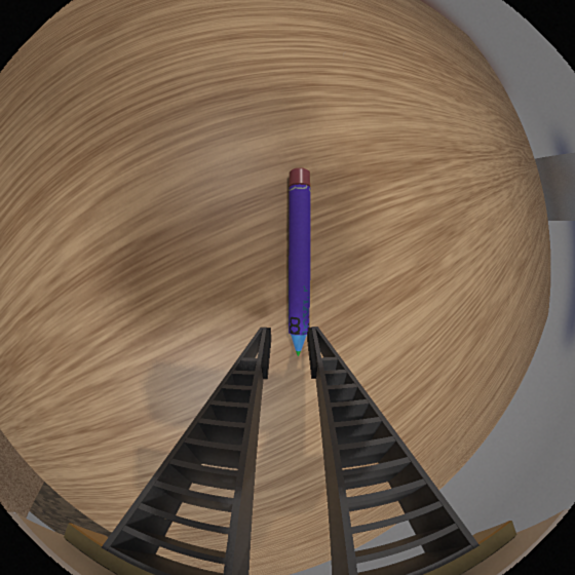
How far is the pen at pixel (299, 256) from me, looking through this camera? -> 10.6 centimeters
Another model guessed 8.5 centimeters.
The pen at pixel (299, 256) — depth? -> 10.6 centimeters
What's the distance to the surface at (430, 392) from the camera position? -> 17.3 centimeters
